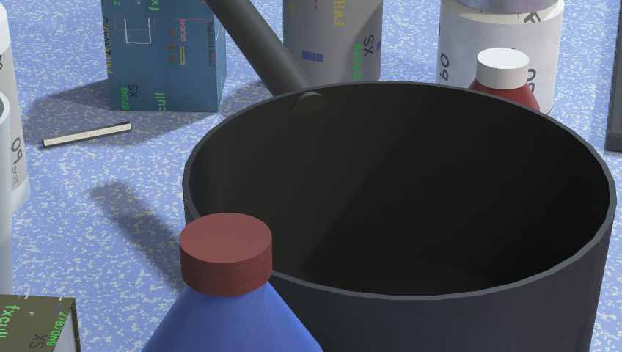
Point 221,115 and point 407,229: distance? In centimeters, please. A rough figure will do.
22 cm
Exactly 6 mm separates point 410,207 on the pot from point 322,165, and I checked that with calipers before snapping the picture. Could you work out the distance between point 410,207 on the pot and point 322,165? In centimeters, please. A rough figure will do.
6 mm can't be right. It looks like about 6 cm.
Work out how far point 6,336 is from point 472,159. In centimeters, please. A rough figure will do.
26 cm
